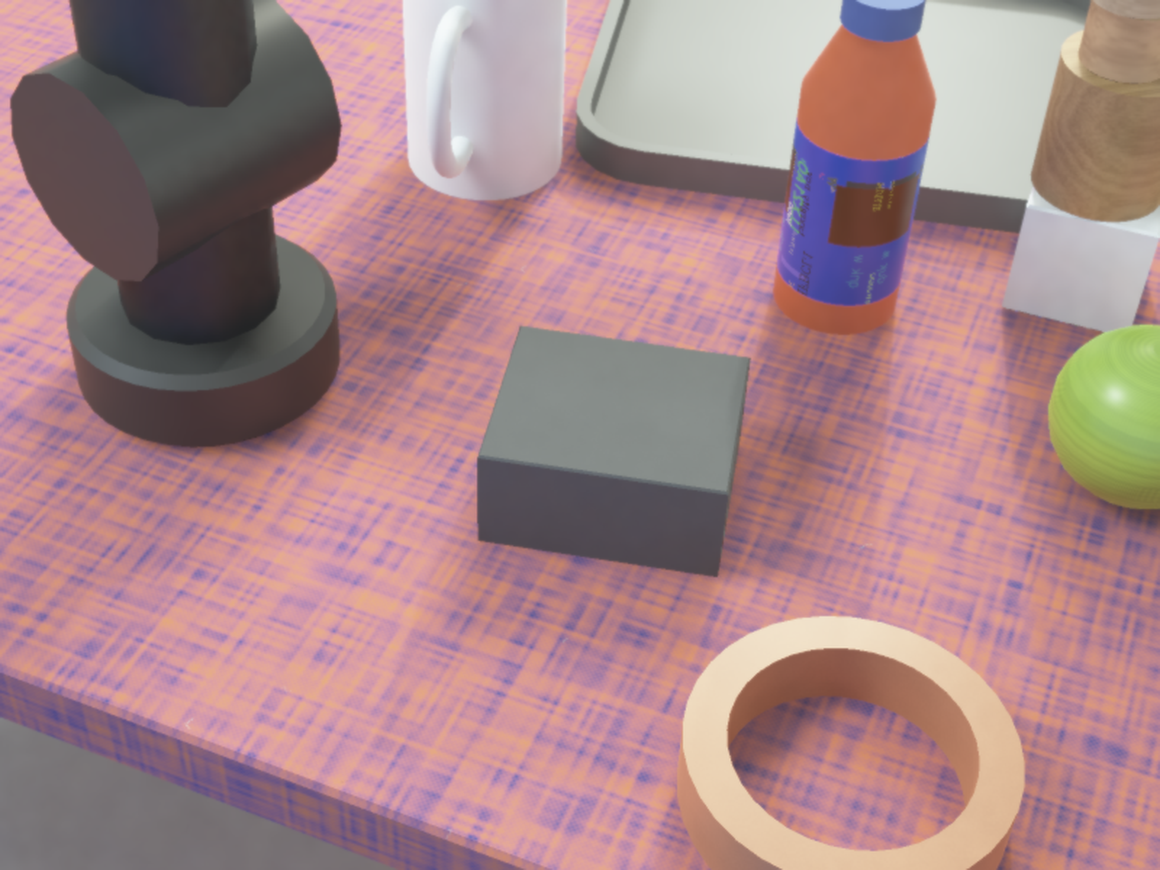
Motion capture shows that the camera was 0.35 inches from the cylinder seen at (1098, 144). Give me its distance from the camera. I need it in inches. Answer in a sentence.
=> It looks closer to 26 inches, so I'd double-check that 0.35 inches.
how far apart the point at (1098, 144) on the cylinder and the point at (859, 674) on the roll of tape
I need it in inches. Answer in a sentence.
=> They're about 9 inches apart.
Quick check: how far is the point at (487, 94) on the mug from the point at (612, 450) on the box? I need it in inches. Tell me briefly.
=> 8 inches
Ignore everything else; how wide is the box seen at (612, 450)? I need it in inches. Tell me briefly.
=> Something like 3 inches.
